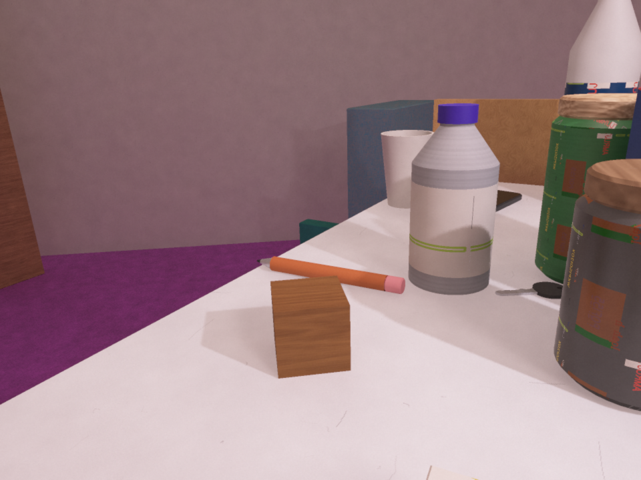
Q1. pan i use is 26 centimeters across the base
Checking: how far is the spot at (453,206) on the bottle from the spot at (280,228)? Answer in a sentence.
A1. The vector from the spot at (453,206) on the bottle to the spot at (280,228) has a length of 278.4 centimeters.

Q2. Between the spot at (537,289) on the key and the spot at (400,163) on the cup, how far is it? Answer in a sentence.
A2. The 3D distance between the spot at (400,163) on the cup and the spot at (537,289) on the key comes to 26.9 centimeters.

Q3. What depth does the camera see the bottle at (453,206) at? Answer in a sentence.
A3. The bottle at (453,206) sits 35.9 centimeters from the camera.

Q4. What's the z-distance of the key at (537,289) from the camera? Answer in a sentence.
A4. Seen from the camera, the key at (537,289) lies at a depth of 38 centimeters.

